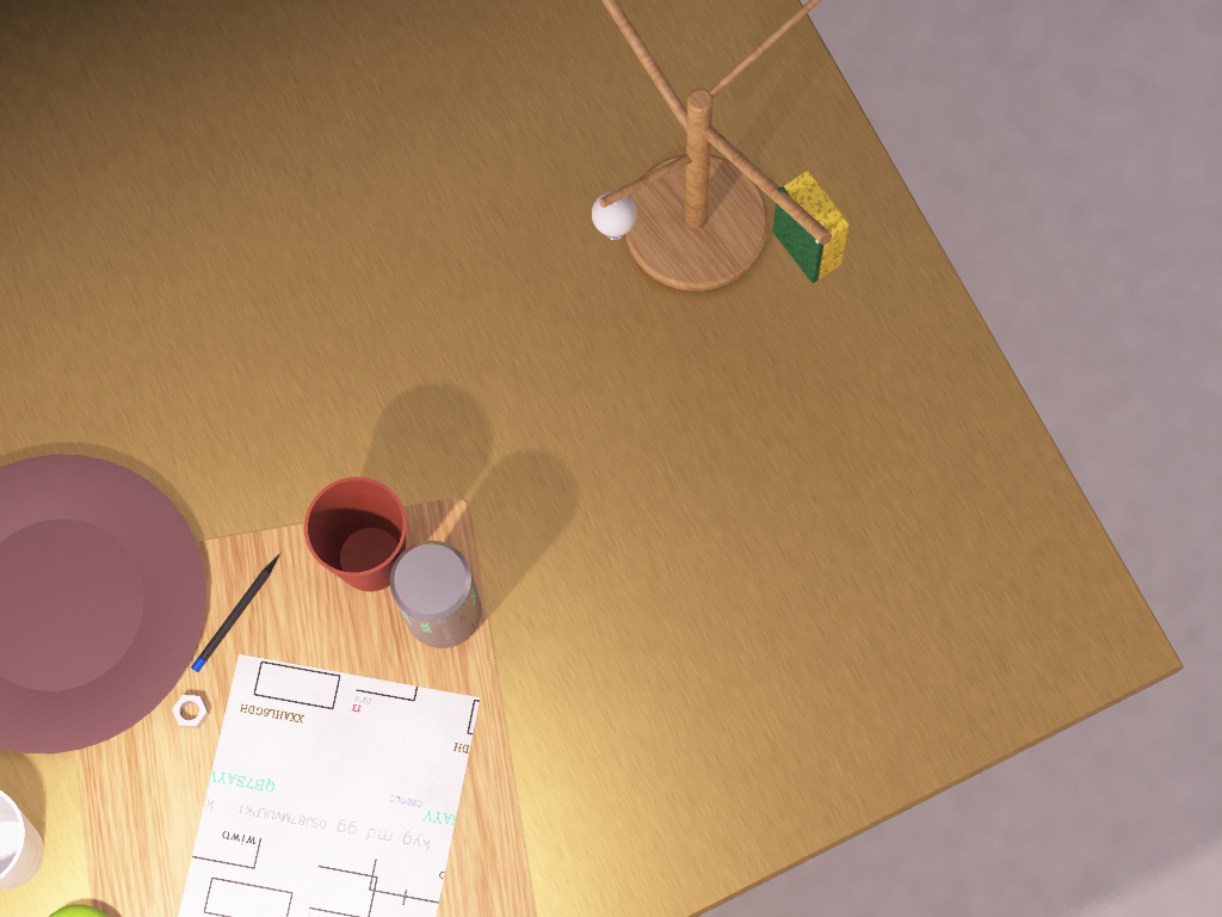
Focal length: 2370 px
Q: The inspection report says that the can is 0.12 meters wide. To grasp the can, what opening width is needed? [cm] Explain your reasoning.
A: True size = 12.0 cm (from the question)
There's nothing to calculate: the width is 12.0 cm.
